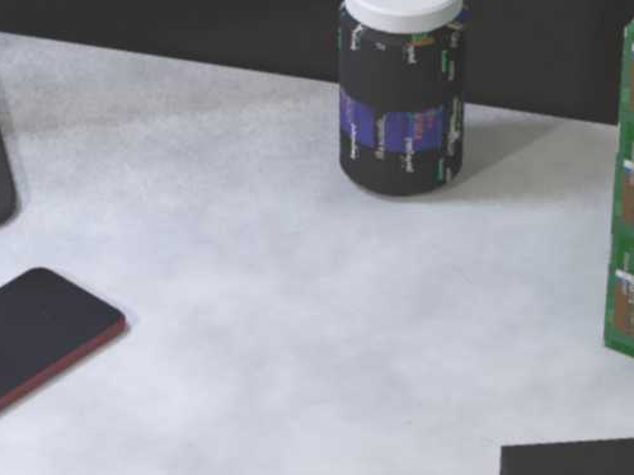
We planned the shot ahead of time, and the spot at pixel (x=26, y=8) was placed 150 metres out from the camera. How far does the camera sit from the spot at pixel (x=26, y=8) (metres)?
That 150 metres doesn't fit this picture. I'd estimate 2.03 metres.
